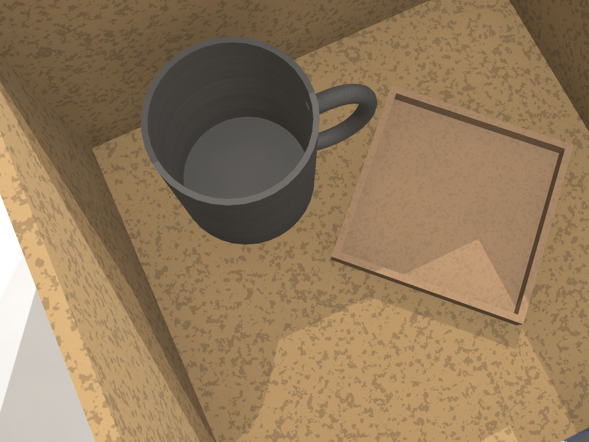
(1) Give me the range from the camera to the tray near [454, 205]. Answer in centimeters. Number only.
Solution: 38.6
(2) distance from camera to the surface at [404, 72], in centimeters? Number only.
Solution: 40.8
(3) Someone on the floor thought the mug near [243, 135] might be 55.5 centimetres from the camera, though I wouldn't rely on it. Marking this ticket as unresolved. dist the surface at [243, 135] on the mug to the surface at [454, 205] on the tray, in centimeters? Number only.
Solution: 13.6
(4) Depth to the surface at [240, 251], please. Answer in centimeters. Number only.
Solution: 38.4
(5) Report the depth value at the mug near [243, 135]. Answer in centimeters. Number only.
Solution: 39.5
